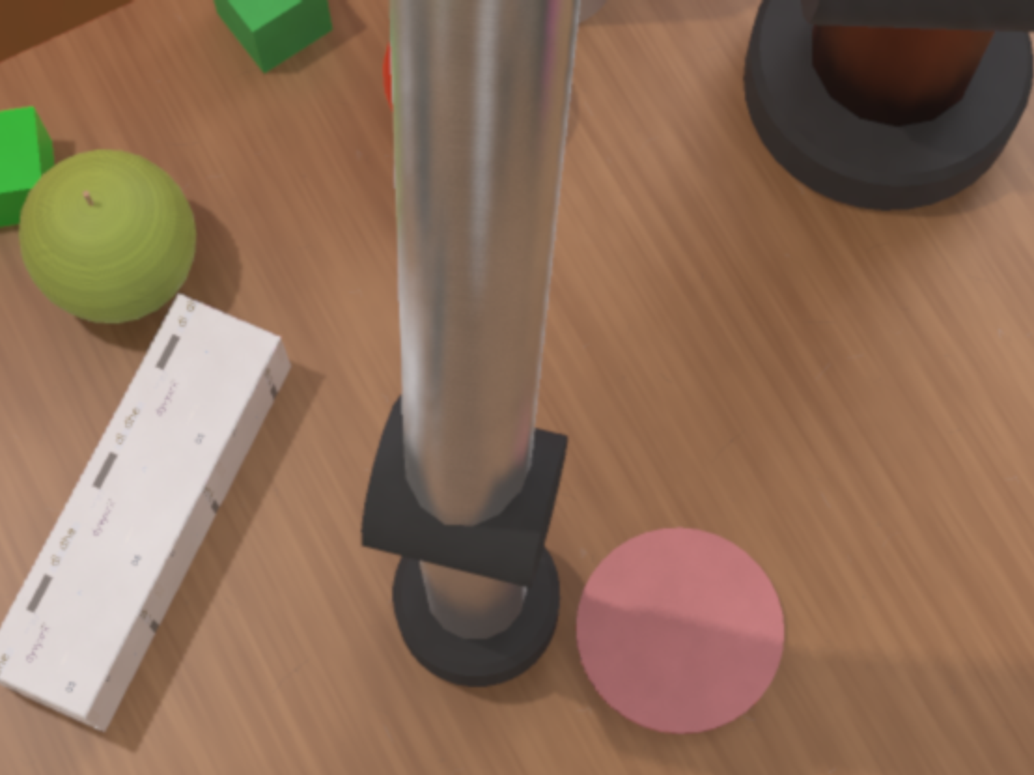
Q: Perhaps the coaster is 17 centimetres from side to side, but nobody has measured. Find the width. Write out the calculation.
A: Distance: about 80.1 cm
Endpoints: (577, 631), (782, 631)
Apparent size = 782 - 577 = 205 px
Focal length: about 1870 px
True size = distance * apparent size / focal length = 80.1 * 205 / 1870 = 8.8 cm
